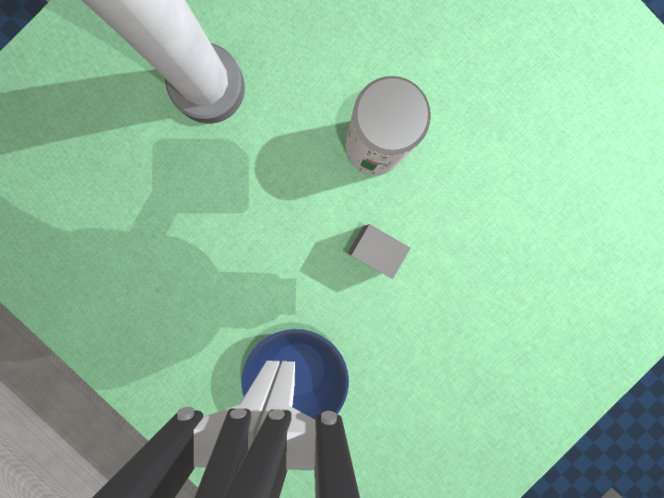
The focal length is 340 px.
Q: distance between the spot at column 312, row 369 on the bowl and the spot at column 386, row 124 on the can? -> ~30.1 cm.
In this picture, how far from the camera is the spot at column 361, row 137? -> ~31.7 cm.
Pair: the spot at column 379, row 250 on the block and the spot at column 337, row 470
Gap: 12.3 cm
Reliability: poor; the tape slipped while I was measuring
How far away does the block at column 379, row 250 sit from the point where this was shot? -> ~36.7 cm.
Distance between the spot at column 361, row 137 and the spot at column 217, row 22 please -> ~26.1 cm.
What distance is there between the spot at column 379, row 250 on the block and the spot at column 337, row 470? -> ~29.9 cm.
